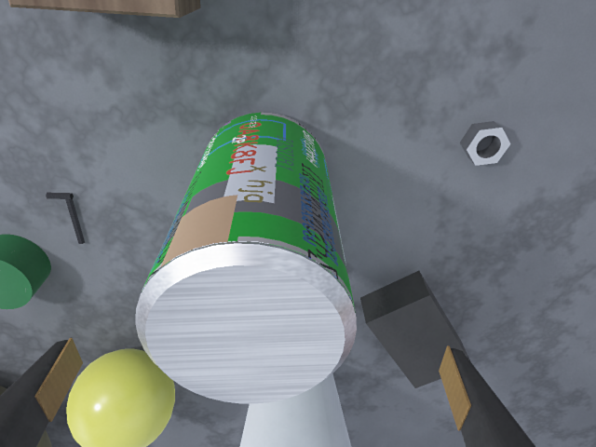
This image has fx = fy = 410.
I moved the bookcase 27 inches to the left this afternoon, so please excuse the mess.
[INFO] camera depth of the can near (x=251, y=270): 4.1 inches
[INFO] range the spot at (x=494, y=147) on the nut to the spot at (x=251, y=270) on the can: 6.5 inches
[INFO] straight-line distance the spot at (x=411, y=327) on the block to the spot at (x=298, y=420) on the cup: 3.5 inches
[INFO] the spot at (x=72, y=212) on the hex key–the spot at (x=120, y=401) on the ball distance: 4.6 inches
